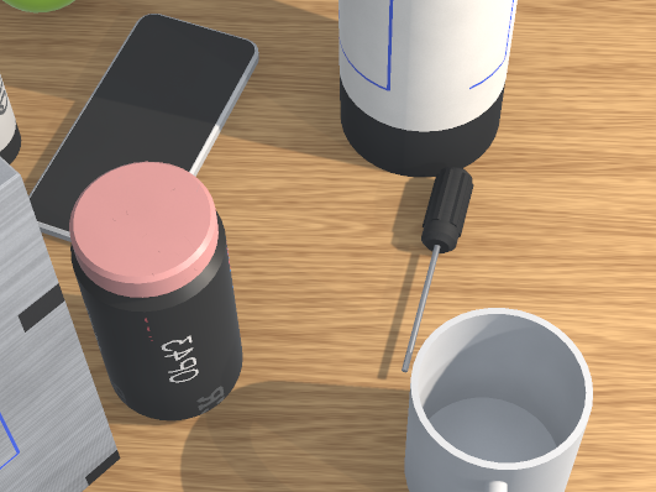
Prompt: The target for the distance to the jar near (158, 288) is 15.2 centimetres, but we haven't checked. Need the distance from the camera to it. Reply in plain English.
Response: The scene depth at the jar near (158, 288) is 54.9 centimetres.

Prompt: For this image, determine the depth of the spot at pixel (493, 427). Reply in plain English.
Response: The z-distance from the camera to the spot at pixel (493, 427) is 64.1 centimetres.

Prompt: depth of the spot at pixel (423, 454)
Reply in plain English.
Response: The camera is separated from the spot at pixel (423, 454) by 57.5 centimetres.

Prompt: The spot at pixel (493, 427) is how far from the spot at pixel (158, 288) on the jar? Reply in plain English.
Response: The direct distance between the spot at pixel (158, 288) on the jar and the spot at pixel (493, 427) works out to 18.6 centimetres.

